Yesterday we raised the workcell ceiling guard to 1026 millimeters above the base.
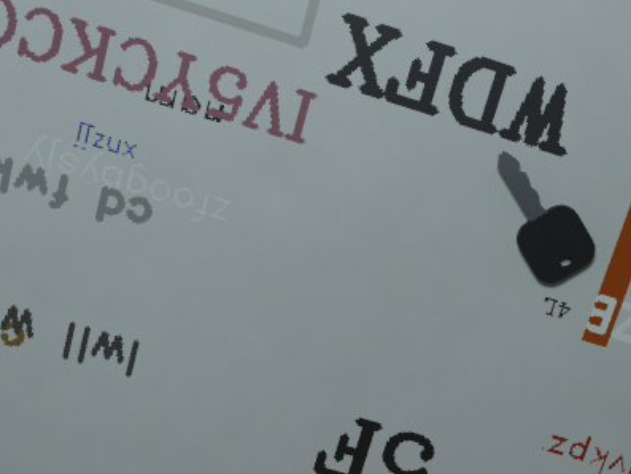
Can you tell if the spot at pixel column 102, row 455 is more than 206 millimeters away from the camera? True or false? True.
